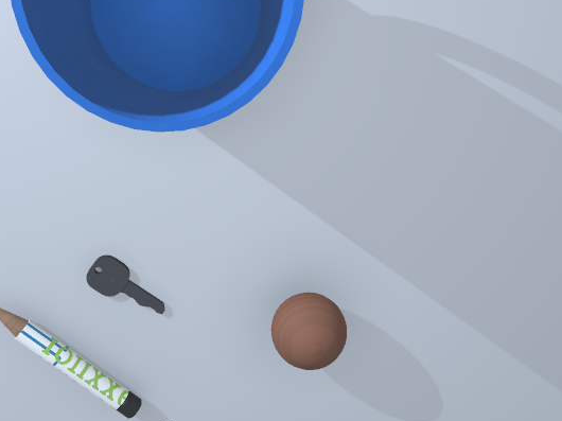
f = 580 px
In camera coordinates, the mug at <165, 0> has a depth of 0.27 m.
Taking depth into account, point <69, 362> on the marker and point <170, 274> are 0.07 m apart.
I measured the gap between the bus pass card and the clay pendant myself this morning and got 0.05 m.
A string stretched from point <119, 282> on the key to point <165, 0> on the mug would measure 0.15 m.
